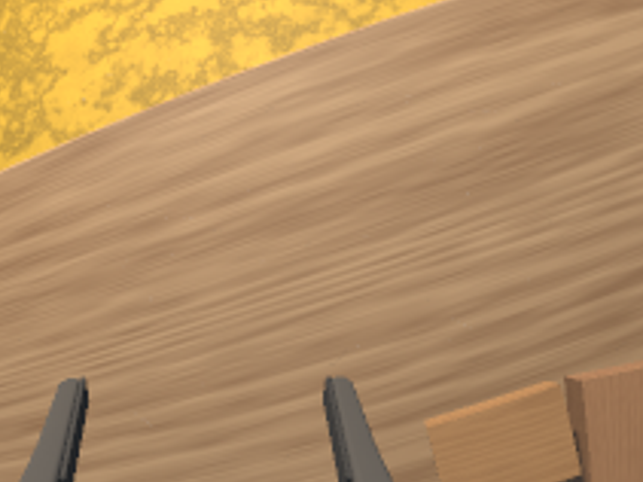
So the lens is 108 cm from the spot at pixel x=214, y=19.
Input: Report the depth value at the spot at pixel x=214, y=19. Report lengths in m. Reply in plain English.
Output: It's 1.08 metres away.
